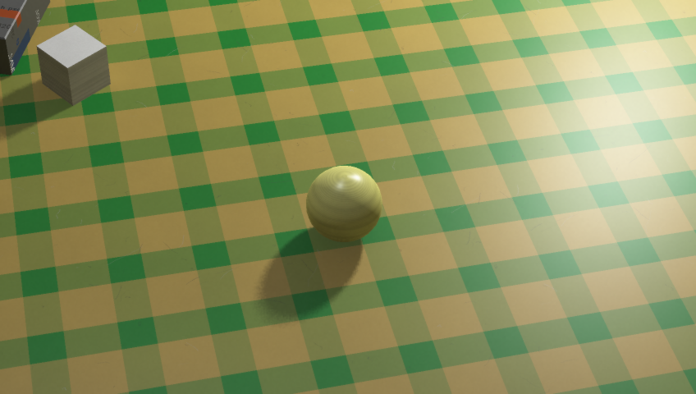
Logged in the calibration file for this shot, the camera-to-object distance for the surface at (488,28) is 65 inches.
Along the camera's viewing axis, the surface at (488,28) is 65 inches out.
